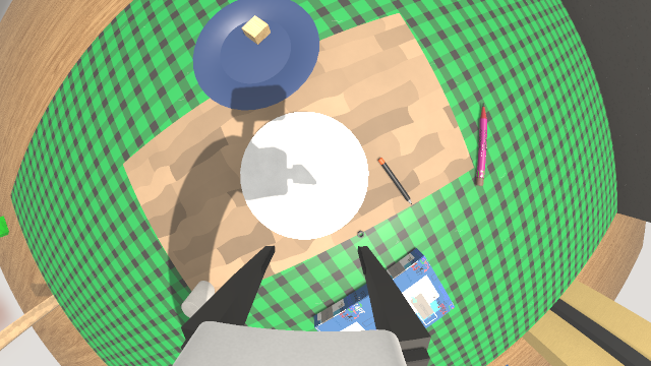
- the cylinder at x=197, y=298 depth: 30.4 cm
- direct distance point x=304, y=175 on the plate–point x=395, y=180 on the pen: 12.9 cm
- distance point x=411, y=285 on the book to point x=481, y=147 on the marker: 24.9 cm
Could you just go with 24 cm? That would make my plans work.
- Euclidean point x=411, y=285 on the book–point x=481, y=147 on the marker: 24.9 cm
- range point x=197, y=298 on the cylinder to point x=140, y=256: 15.6 cm
